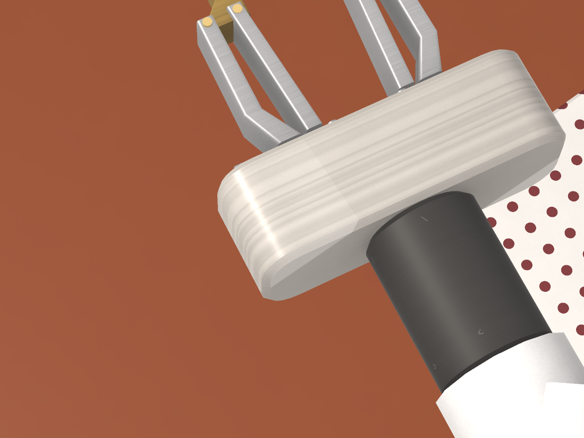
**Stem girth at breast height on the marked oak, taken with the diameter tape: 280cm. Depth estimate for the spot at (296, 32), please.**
205.2cm

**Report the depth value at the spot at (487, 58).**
84.4cm

